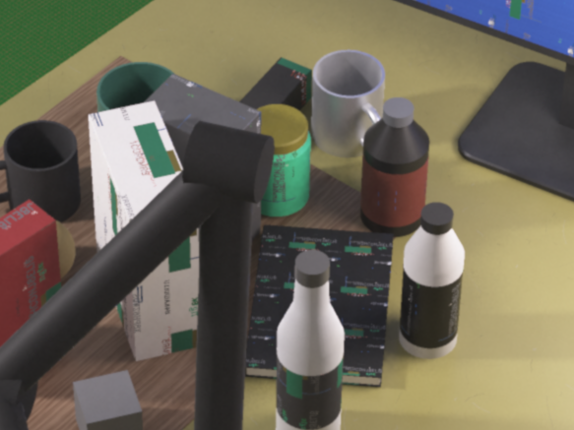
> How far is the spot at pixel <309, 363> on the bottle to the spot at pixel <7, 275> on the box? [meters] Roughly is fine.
That's roughly 0.3 meters.
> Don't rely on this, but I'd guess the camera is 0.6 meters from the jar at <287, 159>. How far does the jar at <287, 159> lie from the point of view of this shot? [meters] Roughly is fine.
It's about 2.4 meters away.
